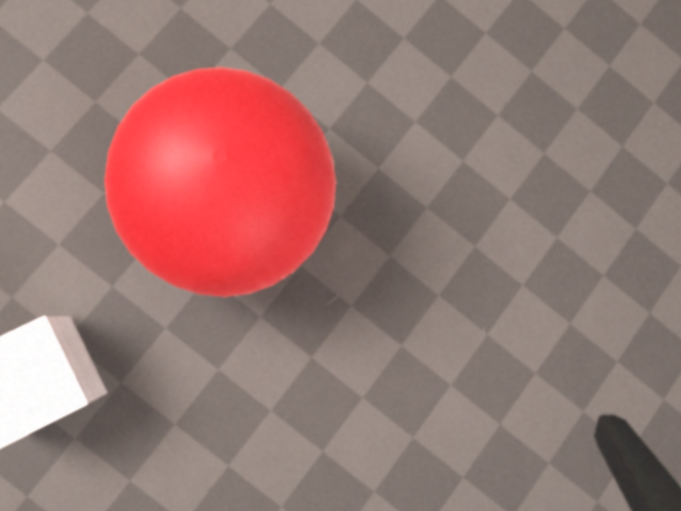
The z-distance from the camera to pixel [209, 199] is 177 millimetres.
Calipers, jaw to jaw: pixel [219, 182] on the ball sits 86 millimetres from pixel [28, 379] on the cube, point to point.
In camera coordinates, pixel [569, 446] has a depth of 241 millimetres.
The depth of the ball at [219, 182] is 163 millimetres.
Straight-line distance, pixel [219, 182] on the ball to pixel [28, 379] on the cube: 86 millimetres.
